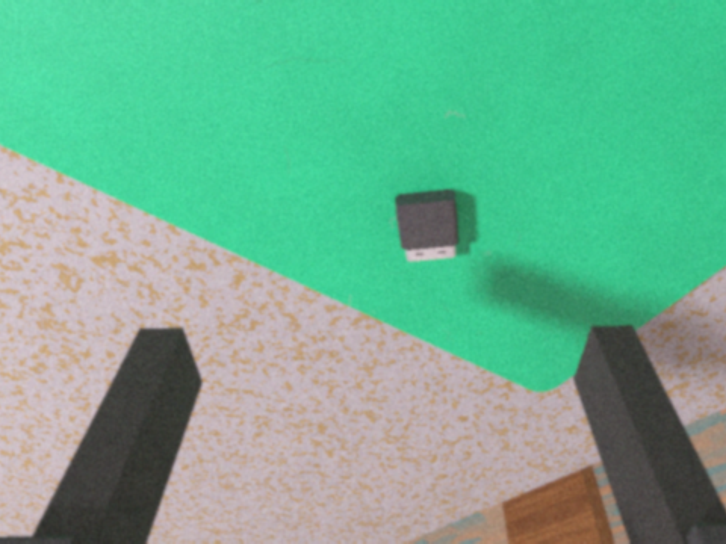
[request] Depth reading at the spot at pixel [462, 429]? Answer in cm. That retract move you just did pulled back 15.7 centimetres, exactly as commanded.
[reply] 30.5 centimetres
